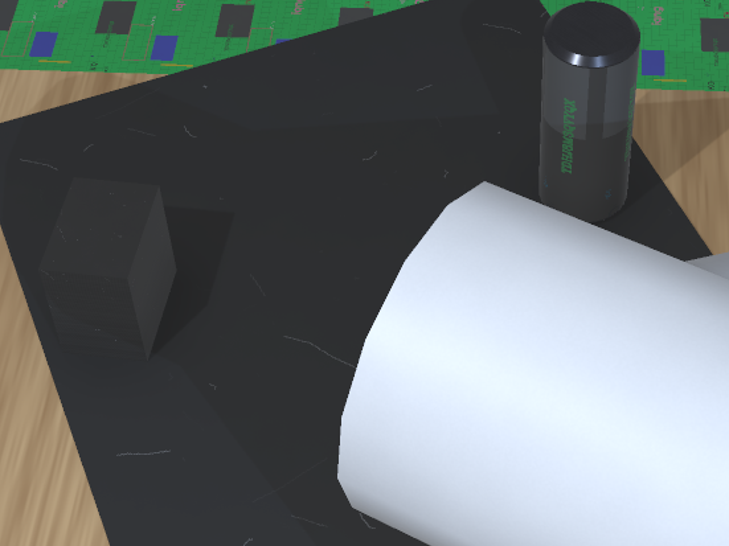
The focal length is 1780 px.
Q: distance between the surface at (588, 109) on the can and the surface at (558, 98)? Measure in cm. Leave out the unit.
1.7
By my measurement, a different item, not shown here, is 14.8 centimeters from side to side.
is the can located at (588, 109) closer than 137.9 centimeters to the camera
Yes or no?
Yes
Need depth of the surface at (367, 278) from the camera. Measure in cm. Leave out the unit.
103.8
